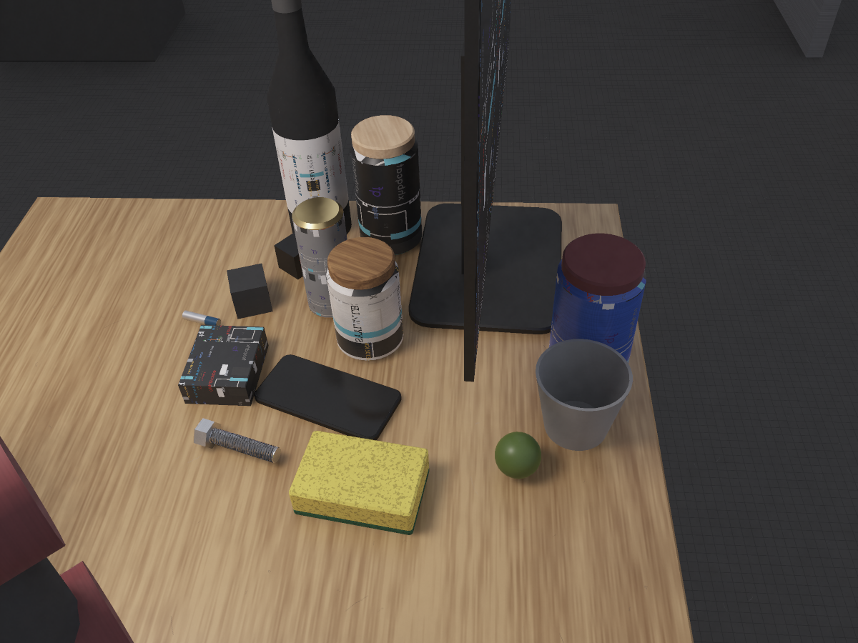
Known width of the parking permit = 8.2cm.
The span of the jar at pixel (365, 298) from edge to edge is 6.9cm.
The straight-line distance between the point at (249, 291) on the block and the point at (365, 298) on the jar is 16.9cm.
